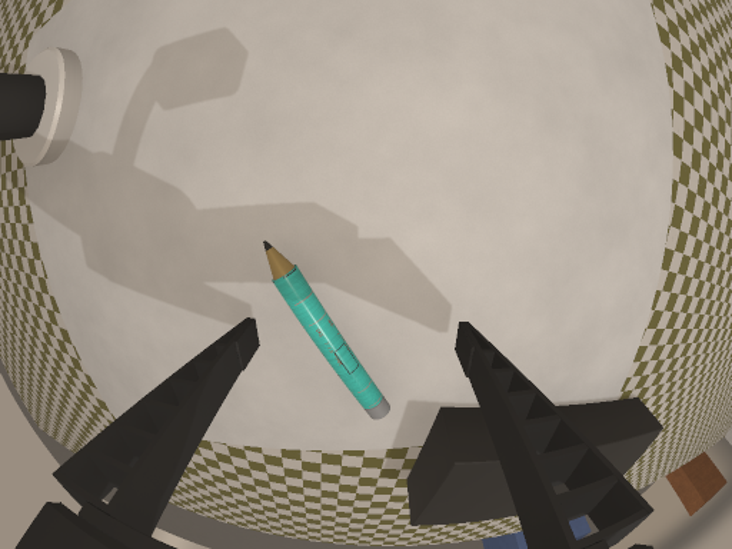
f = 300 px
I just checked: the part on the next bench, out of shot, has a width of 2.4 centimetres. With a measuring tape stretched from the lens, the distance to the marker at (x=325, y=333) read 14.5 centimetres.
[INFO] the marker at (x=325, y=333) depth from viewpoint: 14.5 centimetres.
